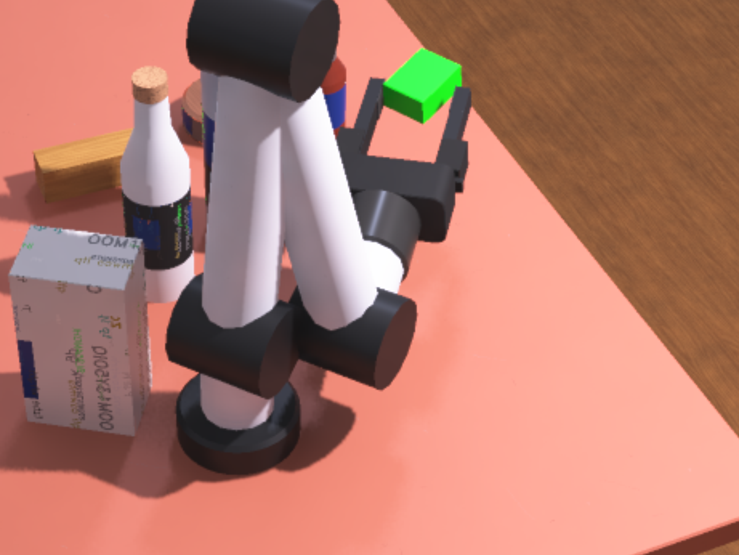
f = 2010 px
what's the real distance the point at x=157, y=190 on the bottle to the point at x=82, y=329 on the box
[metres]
Roughly 0.17 m
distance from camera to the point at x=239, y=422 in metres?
Roughly 1.65 m
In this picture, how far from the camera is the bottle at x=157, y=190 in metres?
Roughly 1.72 m
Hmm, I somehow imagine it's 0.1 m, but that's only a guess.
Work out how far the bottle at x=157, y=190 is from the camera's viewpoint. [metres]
Roughly 1.72 m
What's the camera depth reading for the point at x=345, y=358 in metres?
Roughly 1.62 m
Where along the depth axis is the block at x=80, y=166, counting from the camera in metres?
Roughly 1.9 m
